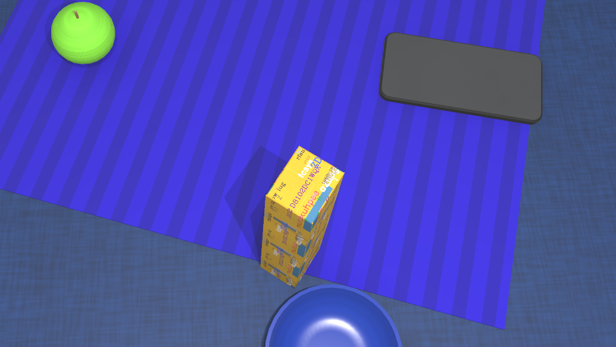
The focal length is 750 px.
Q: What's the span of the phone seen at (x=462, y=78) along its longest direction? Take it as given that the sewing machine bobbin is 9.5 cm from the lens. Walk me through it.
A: Depth ≈ 74.5 cm
Edge pixels: (381, 65), (542, 91)
Size in pixels = √((542 - 381)² + (91 - 65)²) = 163 px
Physical size = depth × size in pixels / focal length = 74.5 × 163 / 750 = 16.2 cm
